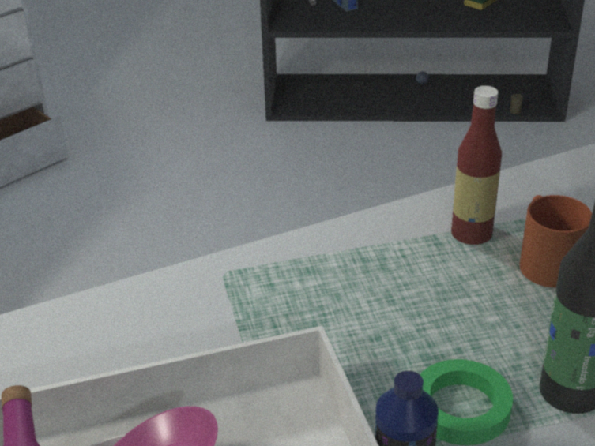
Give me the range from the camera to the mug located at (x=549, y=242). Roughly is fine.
about 131 centimeters
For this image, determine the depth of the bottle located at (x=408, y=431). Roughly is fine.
about 102 centimeters
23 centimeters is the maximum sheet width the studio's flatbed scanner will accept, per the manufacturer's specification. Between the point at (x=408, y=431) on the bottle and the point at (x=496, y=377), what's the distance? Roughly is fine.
about 20 centimeters
